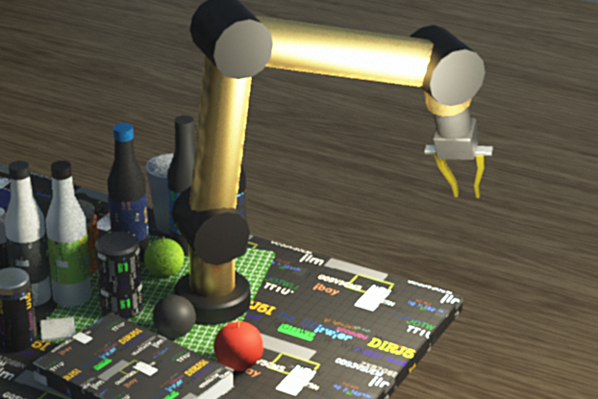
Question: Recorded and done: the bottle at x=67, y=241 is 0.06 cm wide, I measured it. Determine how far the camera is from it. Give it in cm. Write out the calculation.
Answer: 0.06 cm can't be right, so I'll go by the picture.
Actual size ≈ 5.8 cm
Edge pixels: (47, 235), (86, 231)
Size in the image = √((86 − 47)² + (235 − 231)²) = 39 px
Focal length ≈ 1590 px
Distance from the camera = focal length × actual size / size in the image = 1590 × 5.8 / 39 = 236.5 cm
